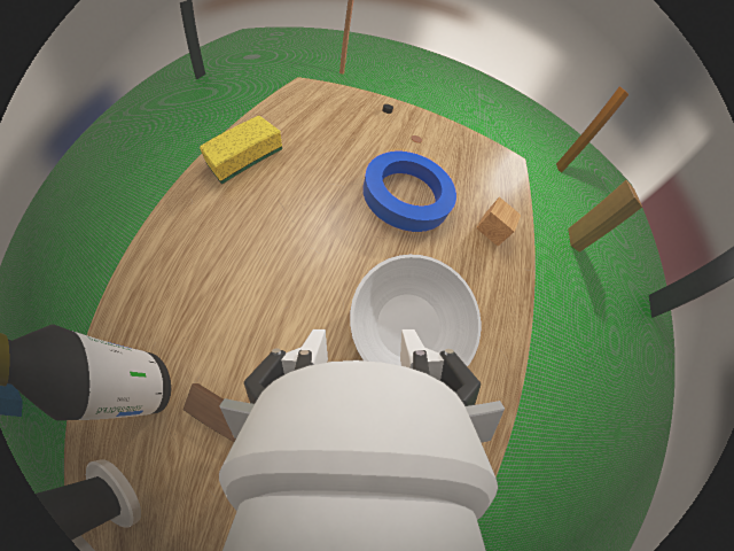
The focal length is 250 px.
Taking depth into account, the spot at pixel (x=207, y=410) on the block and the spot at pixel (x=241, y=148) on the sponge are 11.5 inches apart.
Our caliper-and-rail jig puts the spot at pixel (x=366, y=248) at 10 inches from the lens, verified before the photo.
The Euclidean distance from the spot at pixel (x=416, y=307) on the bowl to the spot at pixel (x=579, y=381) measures 62.9 inches.
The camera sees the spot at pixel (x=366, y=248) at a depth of 10 inches.
